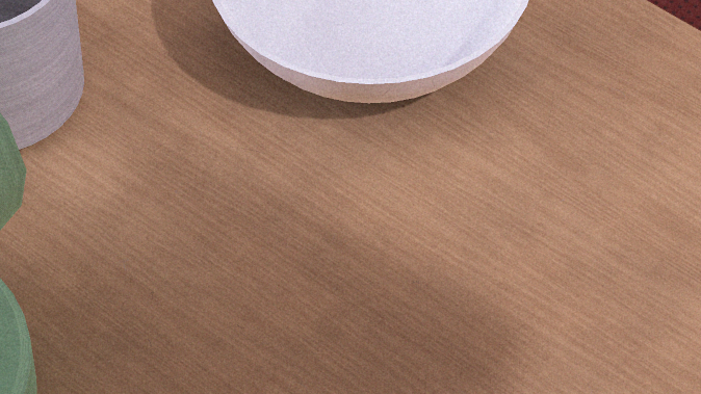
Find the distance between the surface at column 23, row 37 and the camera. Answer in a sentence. It's about 108.2 cm away.
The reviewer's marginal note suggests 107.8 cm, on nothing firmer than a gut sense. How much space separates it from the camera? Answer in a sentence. Its depth is about 108.2 cm.
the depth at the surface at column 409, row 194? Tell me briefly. Looks like 111.6 cm.
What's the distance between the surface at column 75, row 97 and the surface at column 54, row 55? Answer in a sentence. The distance is about 4 cm.
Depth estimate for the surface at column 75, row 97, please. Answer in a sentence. The depth is 114.1 cm.
